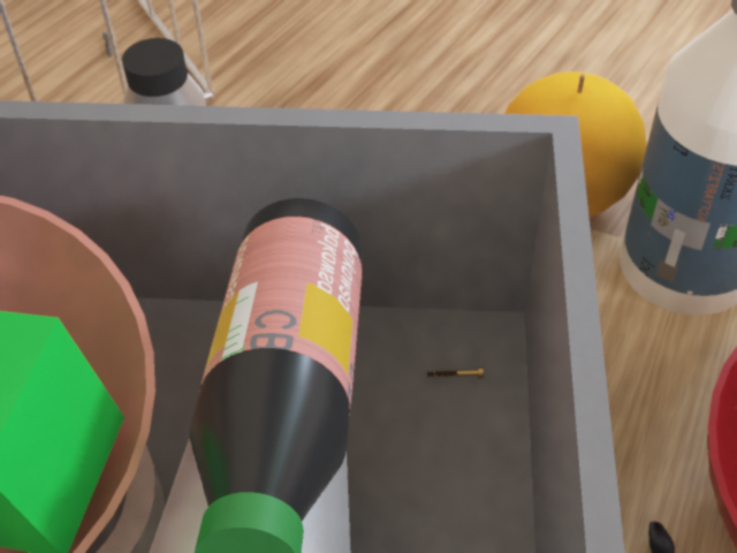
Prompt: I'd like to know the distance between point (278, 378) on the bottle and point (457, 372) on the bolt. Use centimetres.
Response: 17.5 cm

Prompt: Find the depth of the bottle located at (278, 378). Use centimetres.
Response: 31.2 cm

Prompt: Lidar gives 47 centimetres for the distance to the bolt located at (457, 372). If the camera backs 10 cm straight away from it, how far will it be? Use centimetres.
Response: 57 cm

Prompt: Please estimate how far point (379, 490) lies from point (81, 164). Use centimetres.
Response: 19.2 cm

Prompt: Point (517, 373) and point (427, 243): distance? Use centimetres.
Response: 7.5 cm

